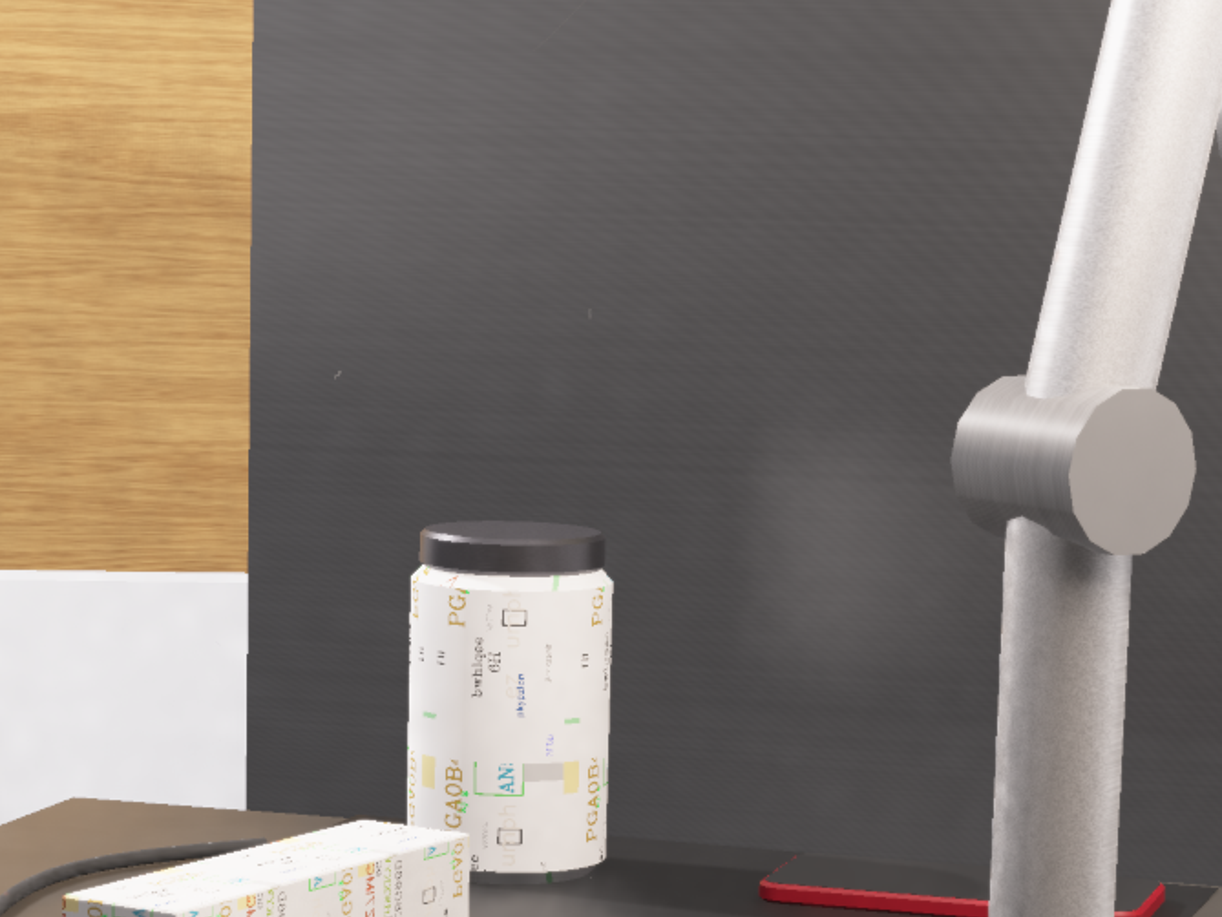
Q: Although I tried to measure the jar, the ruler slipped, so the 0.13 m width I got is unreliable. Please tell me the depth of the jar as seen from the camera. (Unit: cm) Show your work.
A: Real size ≈ 8.0 cm
Edge pixels: (410, 700), (609, 704)
Size in pixels = √((609 − 410)² + (704 − 700)²) = 199 px
Focal length ≈ 3950 px
Distance from the camera = focal length × real size / size in pixels = 3950 × 8.0 / 199 = 158.8 cm
